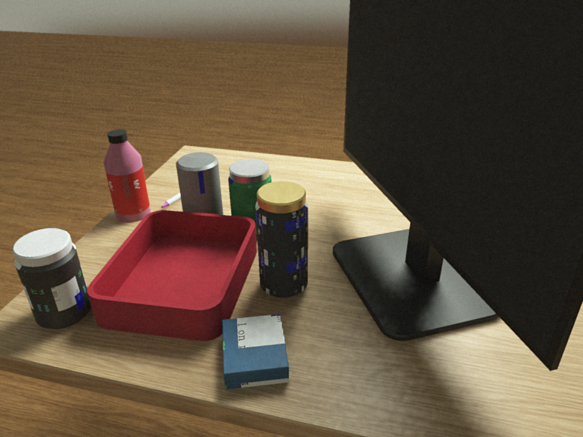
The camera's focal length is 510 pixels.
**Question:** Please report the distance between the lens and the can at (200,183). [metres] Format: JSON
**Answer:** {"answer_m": 0.78}

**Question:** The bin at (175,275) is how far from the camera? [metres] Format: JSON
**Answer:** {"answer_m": 0.737}

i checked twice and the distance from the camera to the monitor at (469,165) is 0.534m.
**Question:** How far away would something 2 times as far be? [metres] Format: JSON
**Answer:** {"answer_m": 1.068}

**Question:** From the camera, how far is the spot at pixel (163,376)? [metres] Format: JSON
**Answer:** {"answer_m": 0.581}

